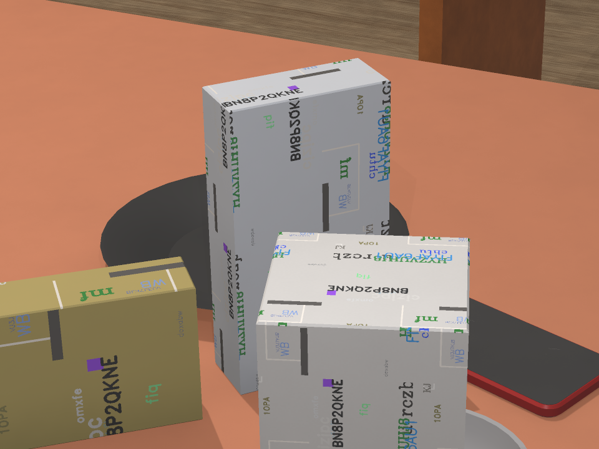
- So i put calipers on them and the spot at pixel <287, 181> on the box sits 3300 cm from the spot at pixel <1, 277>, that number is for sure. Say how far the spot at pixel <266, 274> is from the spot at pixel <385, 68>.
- Around 51.2 cm, point to point.
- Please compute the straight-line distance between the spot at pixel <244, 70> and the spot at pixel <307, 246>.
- 76.8 cm or so.
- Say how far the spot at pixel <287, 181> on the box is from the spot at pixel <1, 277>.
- About 26.4 cm, going by the photo. Is 3300 cm a typo?
